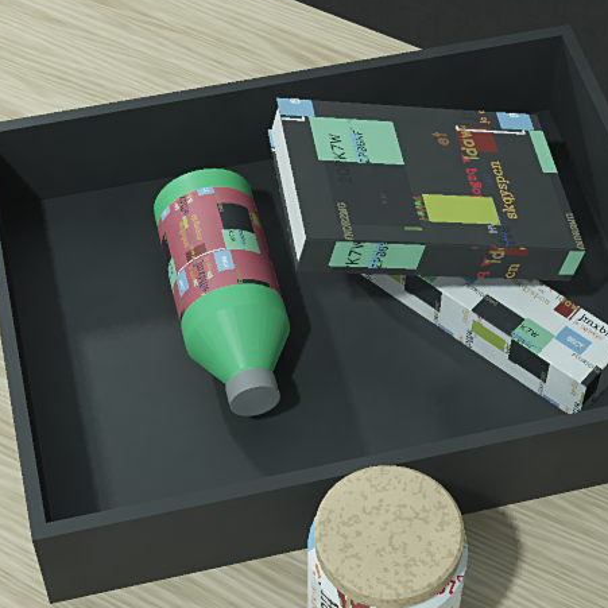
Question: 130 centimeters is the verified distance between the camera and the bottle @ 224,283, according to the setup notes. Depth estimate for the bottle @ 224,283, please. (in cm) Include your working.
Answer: Depth ≈ 130.0 cm (from the question)
No estimate is needed, so the answer is 130.0 cm.
